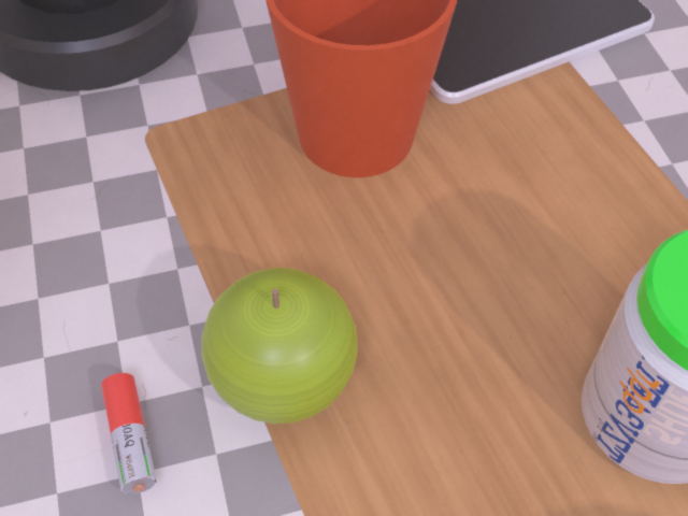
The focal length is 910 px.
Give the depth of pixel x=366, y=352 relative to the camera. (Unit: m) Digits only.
0.414

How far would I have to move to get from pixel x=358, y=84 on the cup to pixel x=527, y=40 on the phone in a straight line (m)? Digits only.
0.162

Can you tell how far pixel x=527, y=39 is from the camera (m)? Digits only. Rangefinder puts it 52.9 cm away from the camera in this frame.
0.529

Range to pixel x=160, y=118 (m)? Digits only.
0.5

